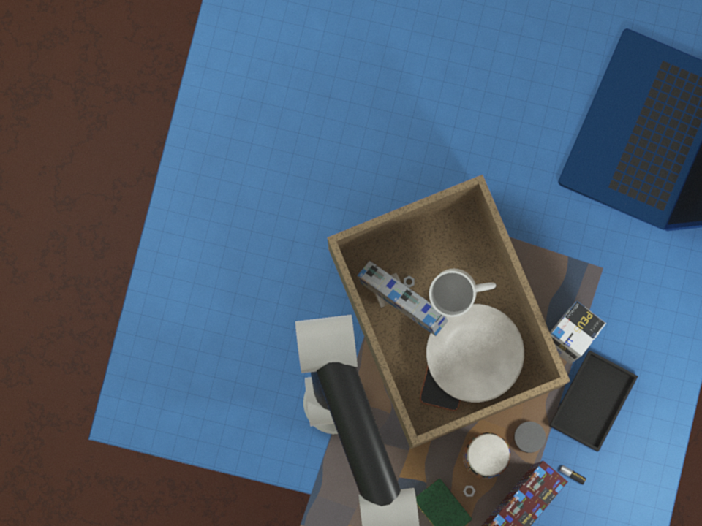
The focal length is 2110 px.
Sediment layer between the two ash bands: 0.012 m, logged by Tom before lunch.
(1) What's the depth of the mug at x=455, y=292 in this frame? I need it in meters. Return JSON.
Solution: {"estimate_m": 3.81}
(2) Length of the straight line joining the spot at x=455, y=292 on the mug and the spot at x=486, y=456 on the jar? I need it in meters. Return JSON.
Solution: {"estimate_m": 0.3}
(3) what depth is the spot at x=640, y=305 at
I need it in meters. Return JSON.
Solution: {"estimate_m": 3.92}
